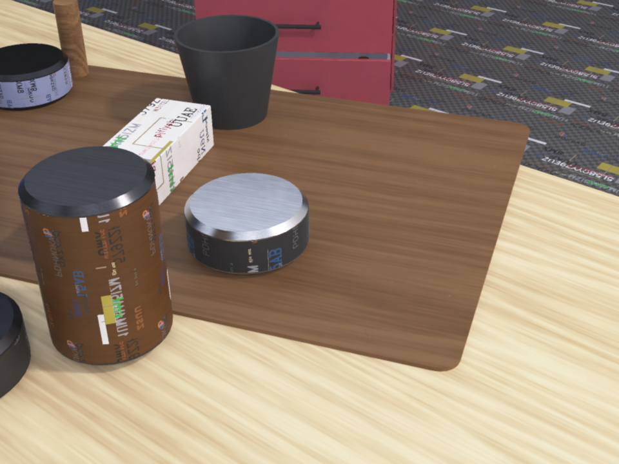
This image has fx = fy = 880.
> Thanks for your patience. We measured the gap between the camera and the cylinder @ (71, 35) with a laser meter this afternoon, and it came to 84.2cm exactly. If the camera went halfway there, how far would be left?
42.1cm
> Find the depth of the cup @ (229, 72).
72.7cm
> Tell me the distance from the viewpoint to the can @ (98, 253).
46.8cm
